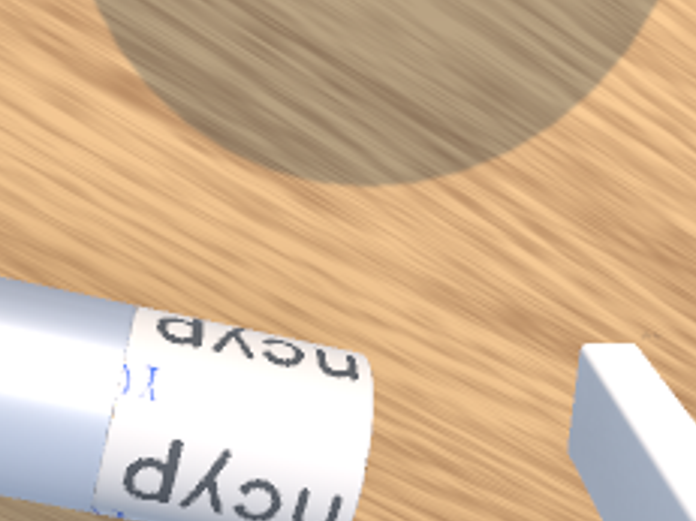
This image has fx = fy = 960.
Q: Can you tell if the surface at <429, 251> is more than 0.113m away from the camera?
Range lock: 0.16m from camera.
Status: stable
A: Yes.
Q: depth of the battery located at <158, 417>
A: The camera is 0.134m from the battery located at <158, 417>.
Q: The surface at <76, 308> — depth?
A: Depth: 0.14m.
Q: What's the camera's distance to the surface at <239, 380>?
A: The depth is 0.139m.
